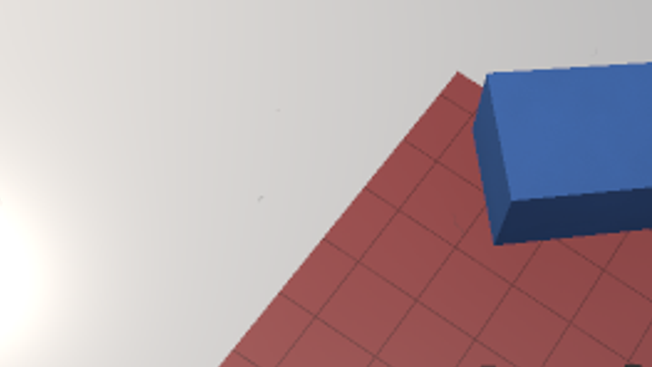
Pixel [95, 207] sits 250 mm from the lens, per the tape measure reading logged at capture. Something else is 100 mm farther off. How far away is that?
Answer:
350 mm
